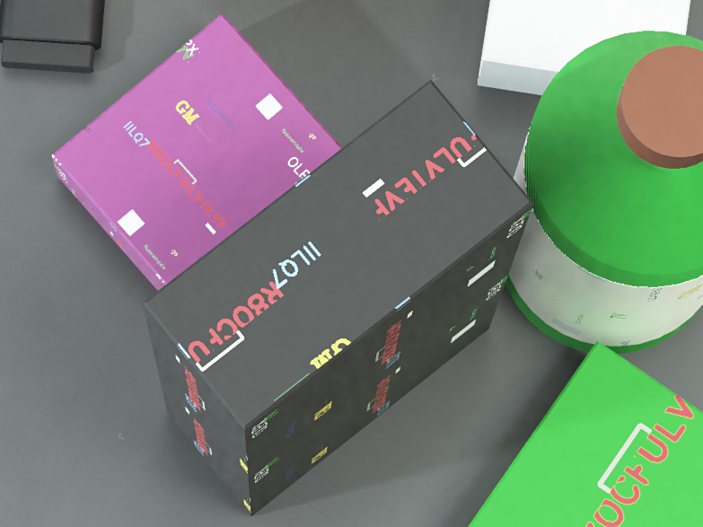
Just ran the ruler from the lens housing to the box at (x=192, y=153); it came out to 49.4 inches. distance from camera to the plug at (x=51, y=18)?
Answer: ~50.8 inches
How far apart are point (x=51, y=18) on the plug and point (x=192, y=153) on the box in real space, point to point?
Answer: ~3.5 inches
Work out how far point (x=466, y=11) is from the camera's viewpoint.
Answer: ~51.6 inches
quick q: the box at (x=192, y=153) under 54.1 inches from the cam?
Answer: yes
